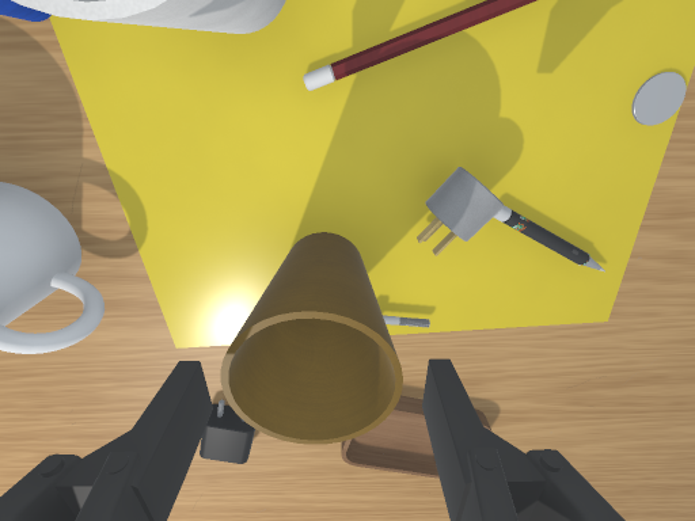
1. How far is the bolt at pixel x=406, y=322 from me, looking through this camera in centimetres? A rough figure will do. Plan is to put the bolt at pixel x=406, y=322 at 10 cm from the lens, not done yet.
approximately 23 cm
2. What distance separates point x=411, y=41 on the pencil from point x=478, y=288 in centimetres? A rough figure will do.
approximately 15 cm
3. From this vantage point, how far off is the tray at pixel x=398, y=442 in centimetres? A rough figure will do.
approximately 30 cm
